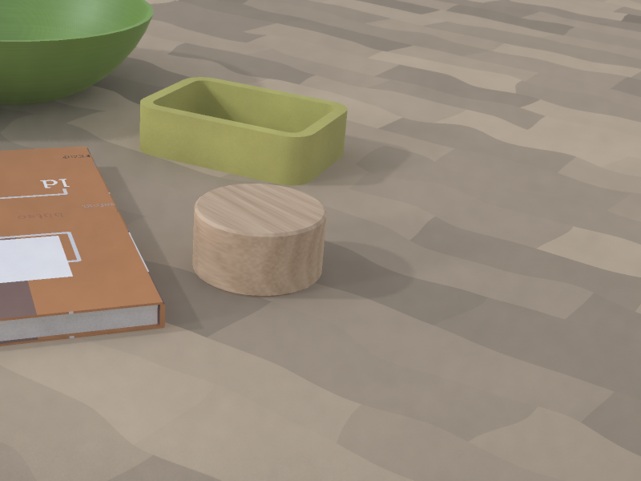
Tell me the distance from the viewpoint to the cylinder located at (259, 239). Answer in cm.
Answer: 43.8 centimeters
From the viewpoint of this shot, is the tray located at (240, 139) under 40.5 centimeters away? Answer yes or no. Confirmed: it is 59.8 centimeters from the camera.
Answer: No
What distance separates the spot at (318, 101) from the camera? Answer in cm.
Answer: 65.1 centimeters
